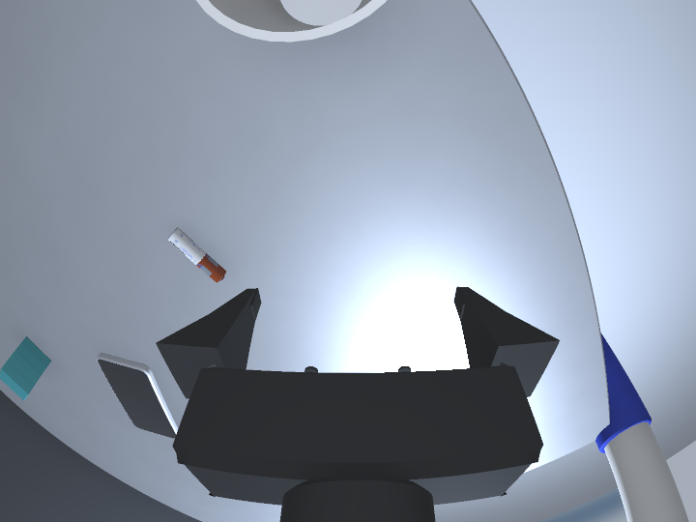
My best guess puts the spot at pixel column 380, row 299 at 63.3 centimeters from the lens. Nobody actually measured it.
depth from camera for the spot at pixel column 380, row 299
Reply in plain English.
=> The camera sees the spot at pixel column 380, row 299 at a depth of 23.1 centimeters.
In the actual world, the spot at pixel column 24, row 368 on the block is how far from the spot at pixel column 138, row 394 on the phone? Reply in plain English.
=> A straight line from the spot at pixel column 24, row 368 on the block to the spot at pixel column 138, row 394 on the phone would be 16.5 centimeters long.
